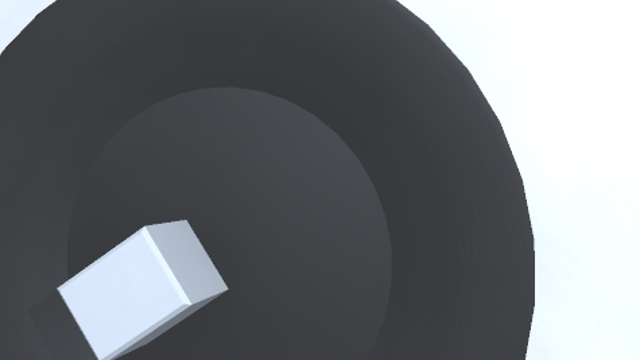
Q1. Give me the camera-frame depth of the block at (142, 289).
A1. 213mm

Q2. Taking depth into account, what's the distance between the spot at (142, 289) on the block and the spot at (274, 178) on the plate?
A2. 55mm

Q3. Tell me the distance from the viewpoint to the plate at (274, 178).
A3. 233mm

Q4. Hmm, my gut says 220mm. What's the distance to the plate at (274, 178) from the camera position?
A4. 233mm

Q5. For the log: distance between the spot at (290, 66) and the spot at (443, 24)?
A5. 52mm

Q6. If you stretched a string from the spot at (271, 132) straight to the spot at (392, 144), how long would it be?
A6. 43mm

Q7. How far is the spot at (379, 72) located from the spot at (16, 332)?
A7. 159mm

